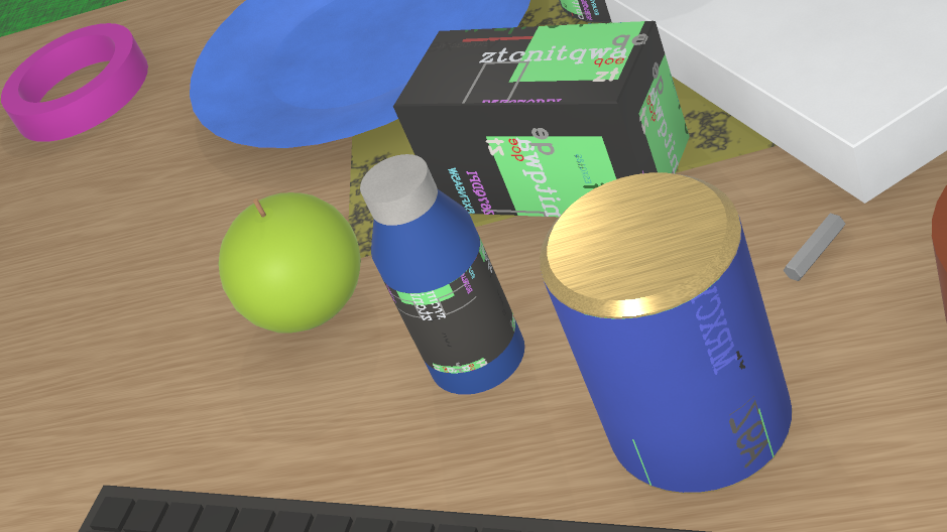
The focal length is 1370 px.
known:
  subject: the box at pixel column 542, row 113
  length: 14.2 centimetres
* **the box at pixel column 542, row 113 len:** 14.2 centimetres
